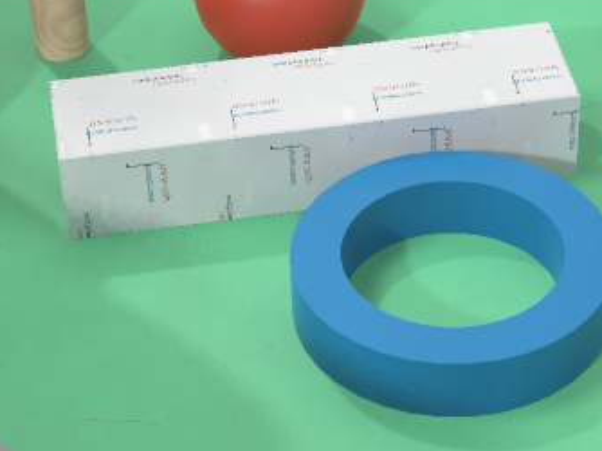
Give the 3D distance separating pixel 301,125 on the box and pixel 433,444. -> 0.134 m
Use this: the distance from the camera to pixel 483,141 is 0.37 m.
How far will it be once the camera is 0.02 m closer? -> 0.35 m
